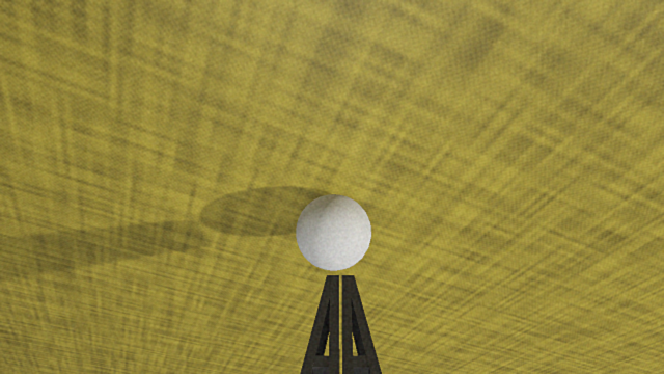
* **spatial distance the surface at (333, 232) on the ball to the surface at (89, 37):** 98 mm.
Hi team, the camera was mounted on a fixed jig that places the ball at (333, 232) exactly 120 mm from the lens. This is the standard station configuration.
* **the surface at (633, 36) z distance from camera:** 96 mm.
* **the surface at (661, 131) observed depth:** 116 mm.
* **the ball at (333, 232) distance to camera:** 120 mm.
